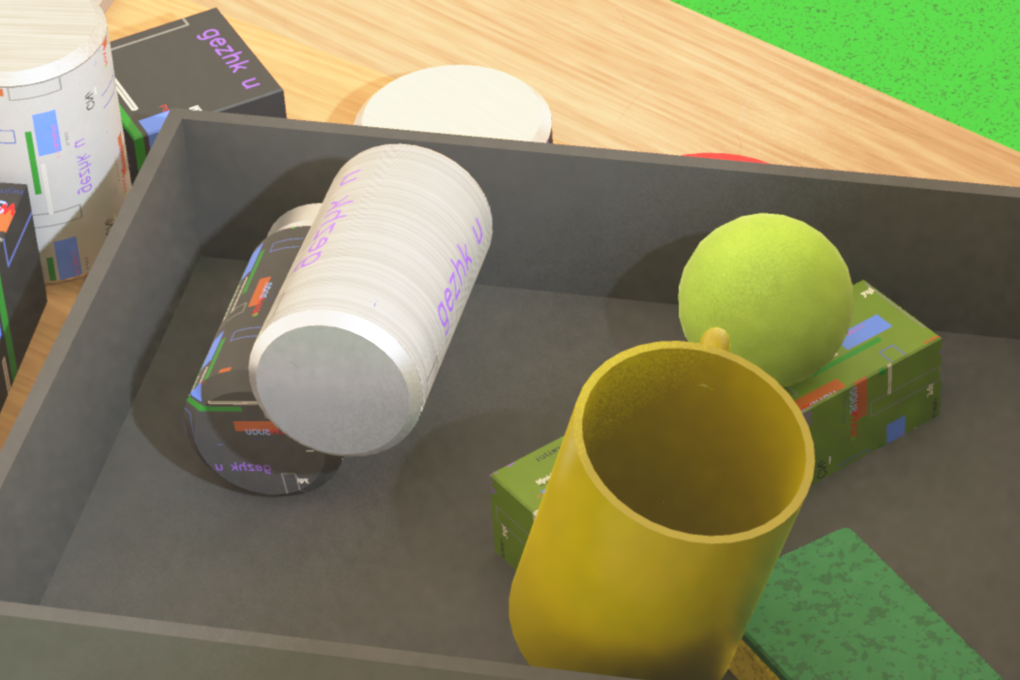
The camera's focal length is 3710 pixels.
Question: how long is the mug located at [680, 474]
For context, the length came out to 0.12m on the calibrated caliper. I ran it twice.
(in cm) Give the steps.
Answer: True size = 12.0 cm, as given
There's nothing to calculate: the length is 12.0 cm.
